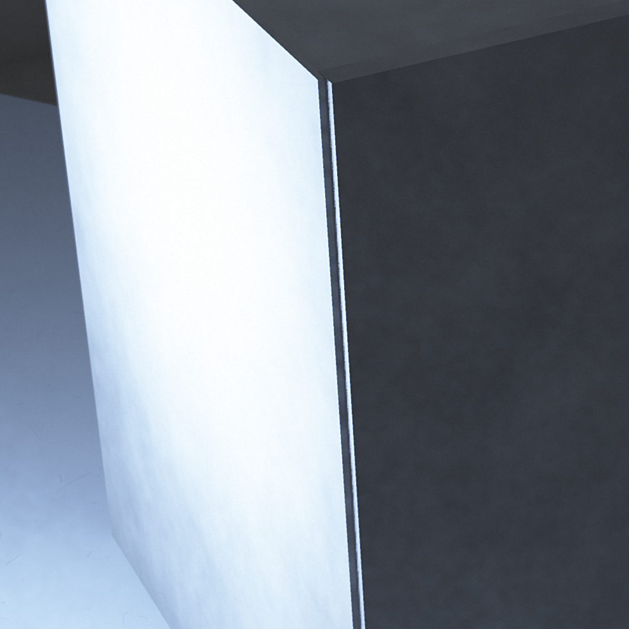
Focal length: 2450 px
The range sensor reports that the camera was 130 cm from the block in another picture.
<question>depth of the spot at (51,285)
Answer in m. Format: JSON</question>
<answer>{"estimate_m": 2.047}</answer>
